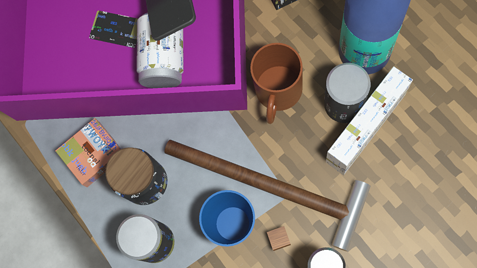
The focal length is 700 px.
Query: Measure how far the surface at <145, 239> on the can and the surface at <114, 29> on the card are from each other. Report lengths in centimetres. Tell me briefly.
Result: About 40.4 cm apart.
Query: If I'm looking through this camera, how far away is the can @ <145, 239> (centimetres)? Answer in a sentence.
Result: Its depth is about 101.1 cm.
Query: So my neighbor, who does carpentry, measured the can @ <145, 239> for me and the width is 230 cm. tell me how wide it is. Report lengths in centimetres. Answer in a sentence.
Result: That 230 cm doesn't fit this picture. I'd estimate 6.4 cm.
